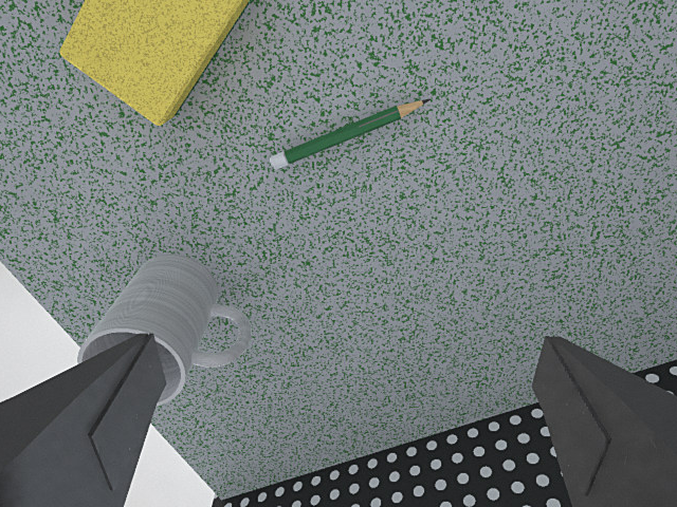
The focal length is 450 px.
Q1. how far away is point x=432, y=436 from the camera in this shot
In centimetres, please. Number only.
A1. 48.1

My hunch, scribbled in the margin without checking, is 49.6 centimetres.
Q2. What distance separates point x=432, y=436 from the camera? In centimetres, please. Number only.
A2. 48.1

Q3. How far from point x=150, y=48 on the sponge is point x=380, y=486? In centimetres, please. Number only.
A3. 43.5

